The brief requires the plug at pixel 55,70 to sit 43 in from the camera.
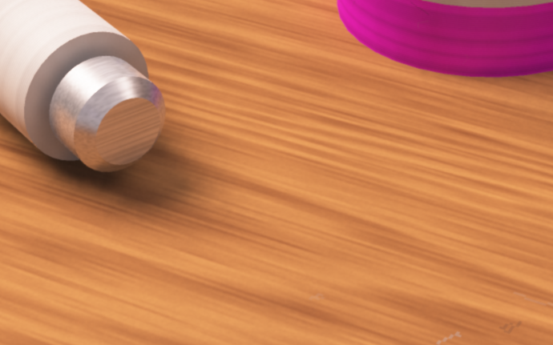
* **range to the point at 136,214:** 12 in
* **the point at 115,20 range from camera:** 14 in
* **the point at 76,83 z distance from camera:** 12 in
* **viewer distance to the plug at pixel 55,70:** 12 in
